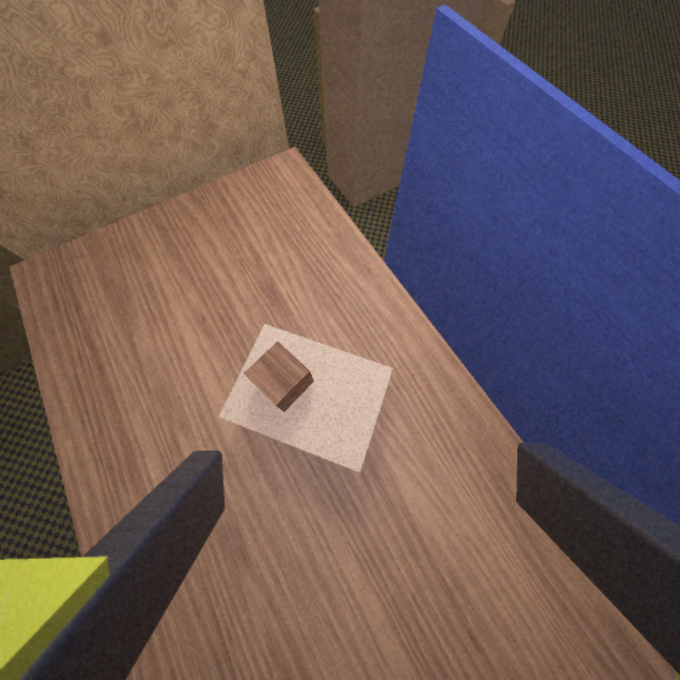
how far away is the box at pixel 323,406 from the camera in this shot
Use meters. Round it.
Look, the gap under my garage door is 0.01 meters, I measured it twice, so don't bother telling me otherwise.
0.34 meters from the camera.
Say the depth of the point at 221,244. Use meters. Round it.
Looks like 0.51 meters.
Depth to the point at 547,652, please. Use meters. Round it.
I'd estimate 0.32 meters.
